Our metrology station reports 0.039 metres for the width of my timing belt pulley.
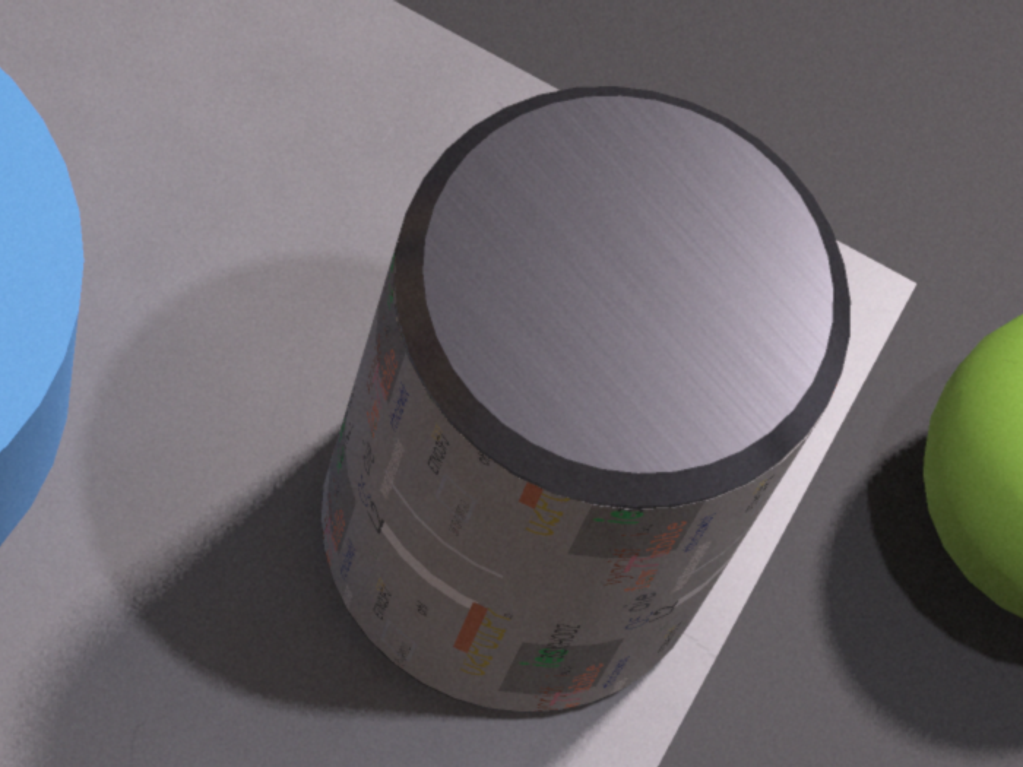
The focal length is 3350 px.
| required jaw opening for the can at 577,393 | 0.072 metres |
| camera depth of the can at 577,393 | 0.522 metres |
